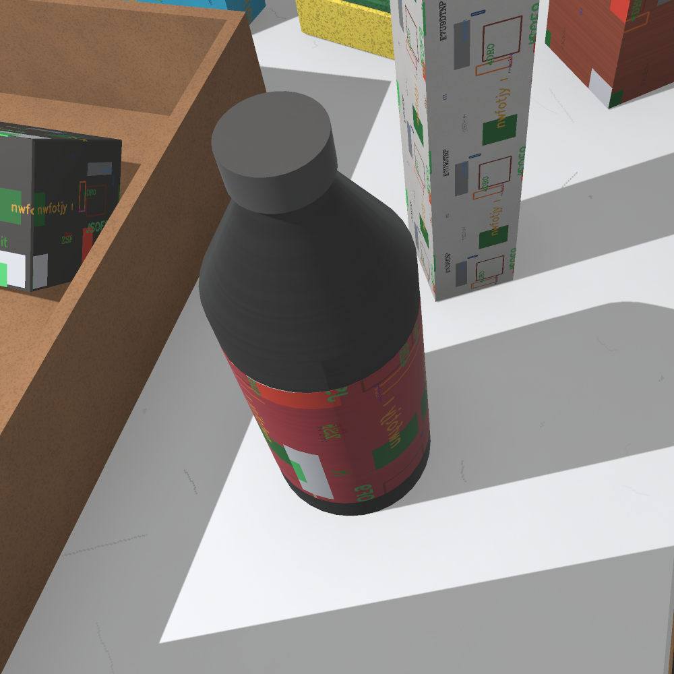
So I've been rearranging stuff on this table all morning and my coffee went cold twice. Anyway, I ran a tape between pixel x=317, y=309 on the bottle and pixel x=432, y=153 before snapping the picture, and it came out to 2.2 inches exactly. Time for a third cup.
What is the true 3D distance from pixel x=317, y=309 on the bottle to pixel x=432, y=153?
According to the information above, 2.2 inches.
